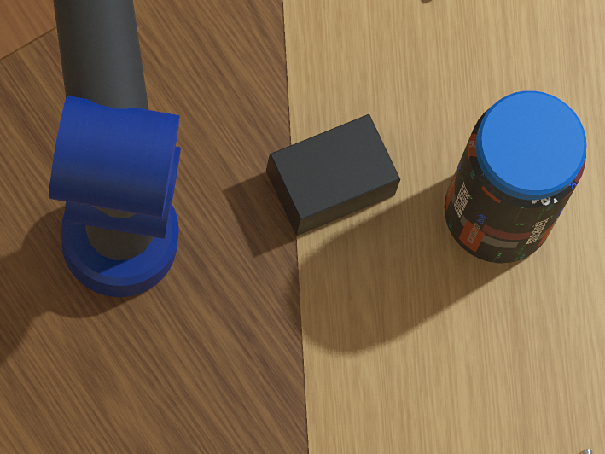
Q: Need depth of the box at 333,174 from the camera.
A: 178 cm
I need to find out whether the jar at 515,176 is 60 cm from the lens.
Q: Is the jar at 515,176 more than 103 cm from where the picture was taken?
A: yes
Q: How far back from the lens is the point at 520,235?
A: 175 cm
